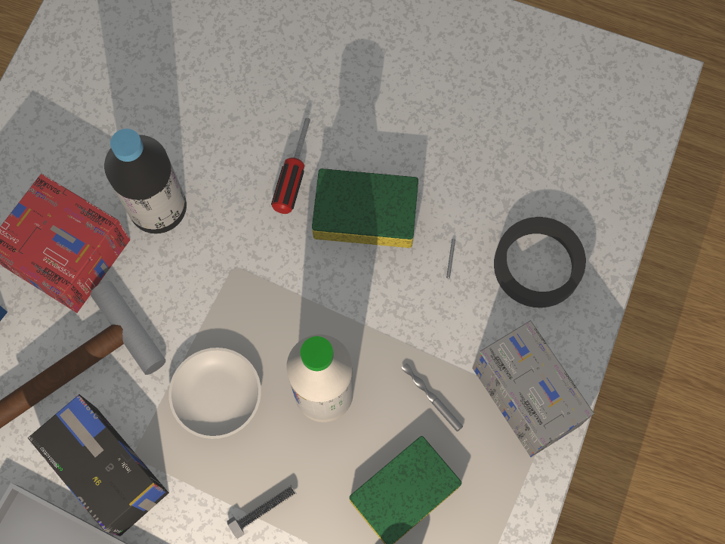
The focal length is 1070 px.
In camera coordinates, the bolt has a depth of 1110 millimeters.
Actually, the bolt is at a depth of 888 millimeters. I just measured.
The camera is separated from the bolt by 888 millimeters.
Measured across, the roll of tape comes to 78 millimeters.
